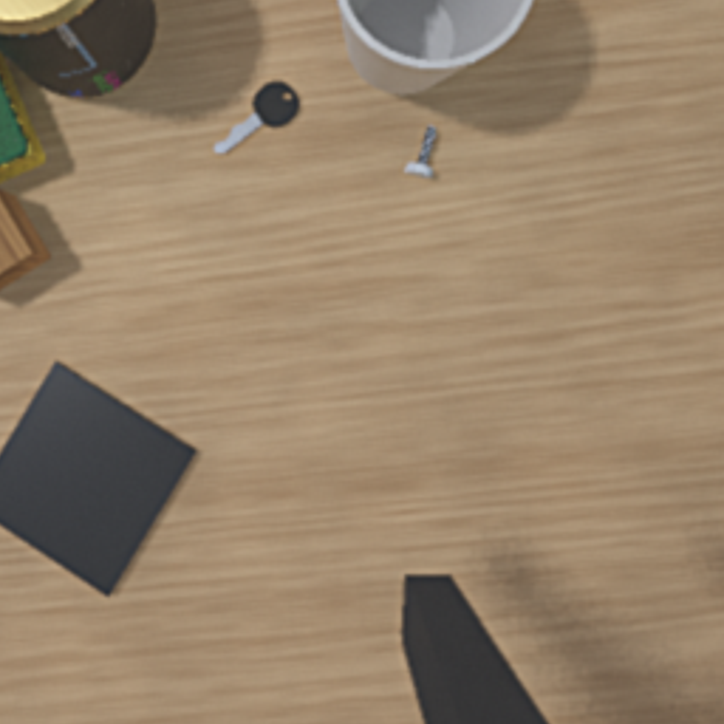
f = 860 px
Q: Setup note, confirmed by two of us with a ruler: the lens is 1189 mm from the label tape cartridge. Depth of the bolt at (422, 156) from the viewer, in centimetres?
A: 40.4
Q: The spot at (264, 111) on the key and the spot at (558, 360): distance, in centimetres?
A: 17.8
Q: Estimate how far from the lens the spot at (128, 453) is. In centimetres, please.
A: 40.2
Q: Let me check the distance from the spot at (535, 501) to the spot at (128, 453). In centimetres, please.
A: 18.7
